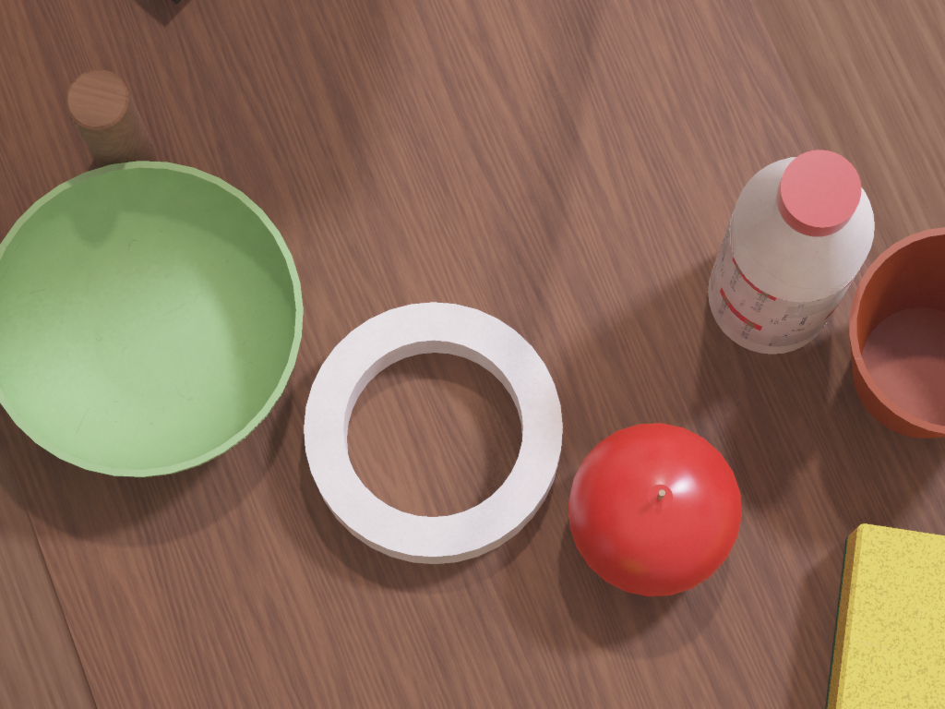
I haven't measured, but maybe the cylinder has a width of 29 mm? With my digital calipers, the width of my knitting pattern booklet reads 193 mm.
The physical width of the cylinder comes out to 25 mm.
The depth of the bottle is 877 mm.
